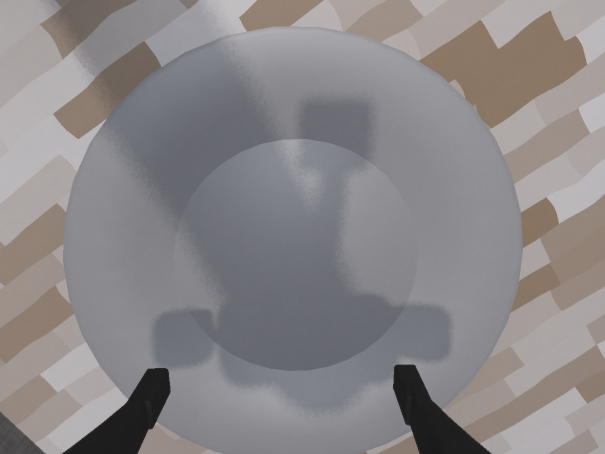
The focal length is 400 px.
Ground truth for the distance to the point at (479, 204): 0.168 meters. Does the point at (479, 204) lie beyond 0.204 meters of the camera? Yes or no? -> No.
